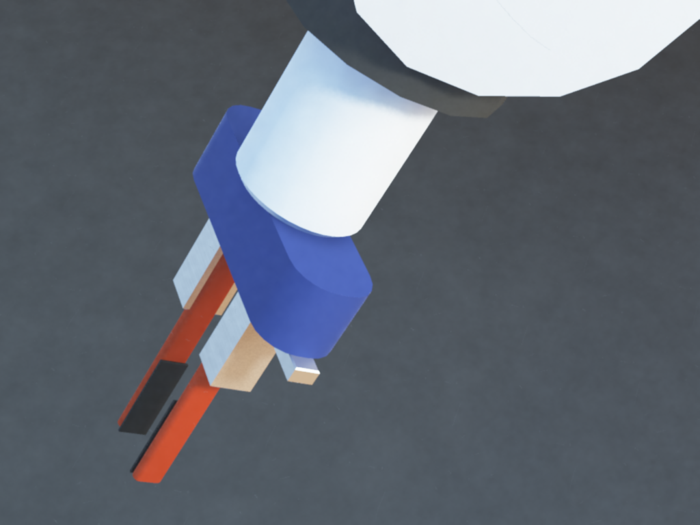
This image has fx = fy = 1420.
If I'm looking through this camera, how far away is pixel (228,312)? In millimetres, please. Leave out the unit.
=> 463
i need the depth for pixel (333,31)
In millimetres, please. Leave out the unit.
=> 393
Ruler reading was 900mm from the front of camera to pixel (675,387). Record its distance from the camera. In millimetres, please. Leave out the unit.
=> 900
